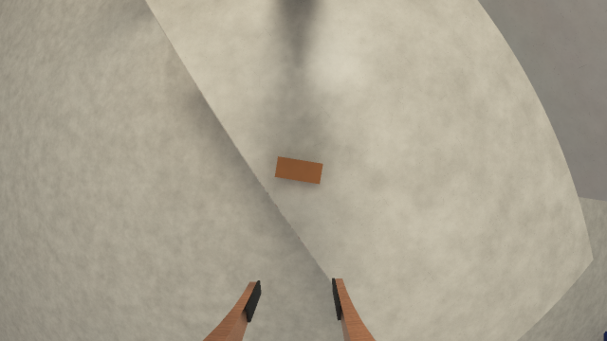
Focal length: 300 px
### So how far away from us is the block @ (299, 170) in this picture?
438 mm.

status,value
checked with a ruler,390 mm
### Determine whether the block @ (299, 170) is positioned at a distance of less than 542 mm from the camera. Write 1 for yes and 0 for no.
1

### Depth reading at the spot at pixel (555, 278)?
413 mm.

